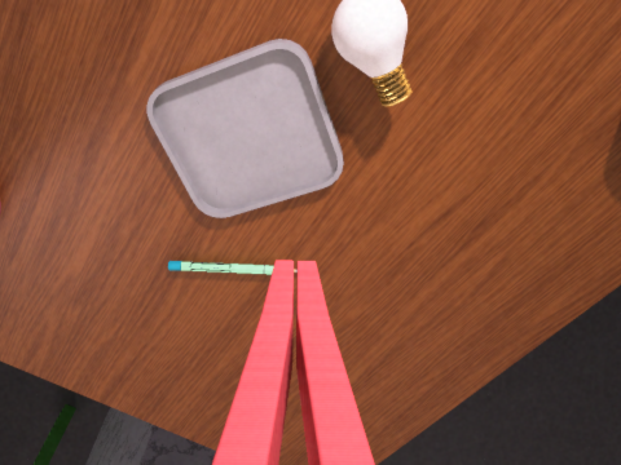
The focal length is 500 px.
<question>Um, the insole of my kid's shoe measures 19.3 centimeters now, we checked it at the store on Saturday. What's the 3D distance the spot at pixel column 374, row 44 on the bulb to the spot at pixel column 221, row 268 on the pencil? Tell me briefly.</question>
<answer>About 27.4 centimeters apart.</answer>
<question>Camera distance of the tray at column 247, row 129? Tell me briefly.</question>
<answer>43.9 centimeters or so.</answer>
